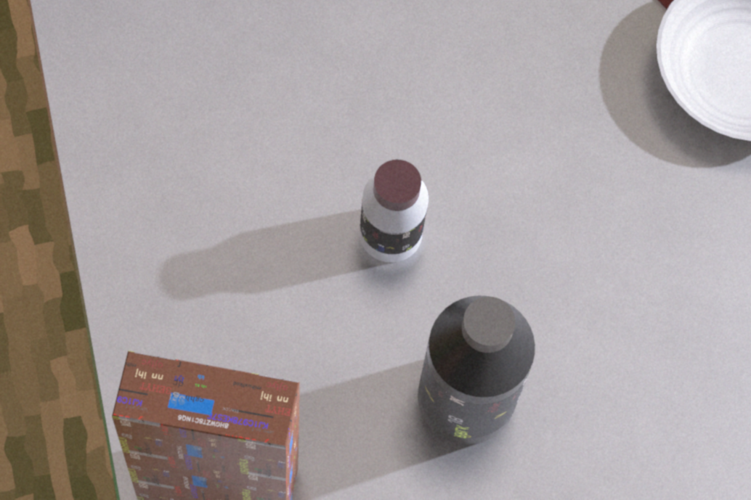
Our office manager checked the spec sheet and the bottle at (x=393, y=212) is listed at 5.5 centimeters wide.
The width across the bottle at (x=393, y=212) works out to 5.5 centimeters.
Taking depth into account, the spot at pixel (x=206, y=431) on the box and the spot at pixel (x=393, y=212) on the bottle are 31.6 centimeters apart.
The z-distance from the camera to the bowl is 180.2 centimeters.
